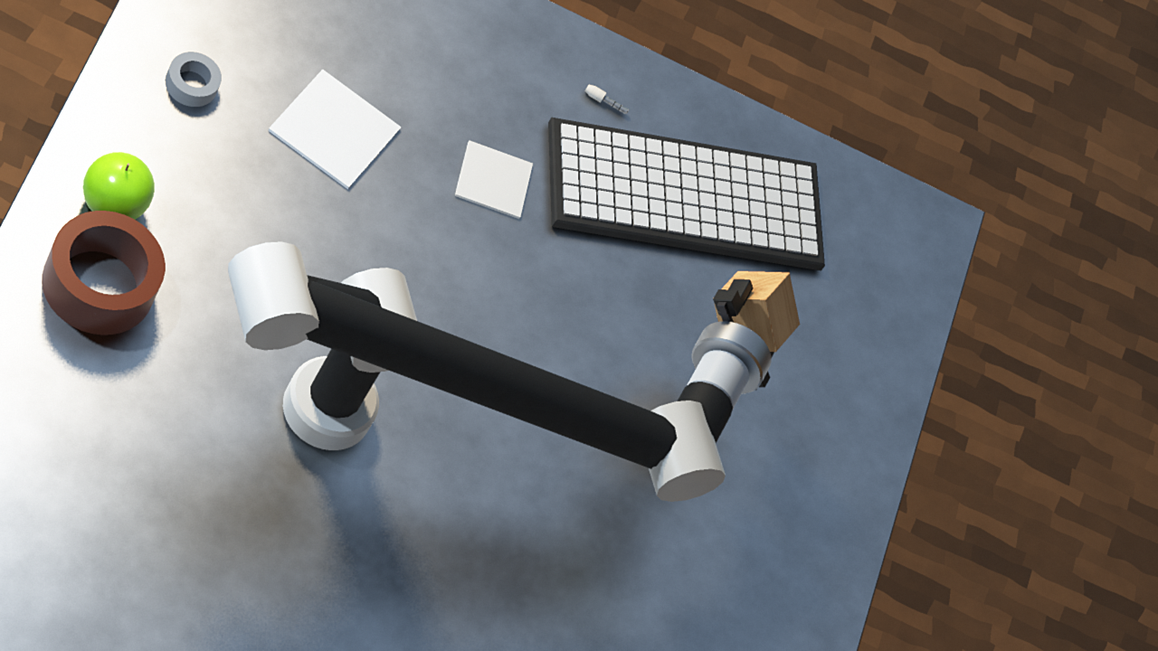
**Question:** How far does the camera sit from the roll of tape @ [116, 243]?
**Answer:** 3.16m

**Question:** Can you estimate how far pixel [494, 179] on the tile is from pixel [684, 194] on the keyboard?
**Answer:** 0.21m

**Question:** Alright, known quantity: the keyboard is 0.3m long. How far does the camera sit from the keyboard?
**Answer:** 3.43m

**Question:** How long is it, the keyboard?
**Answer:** 0.3m

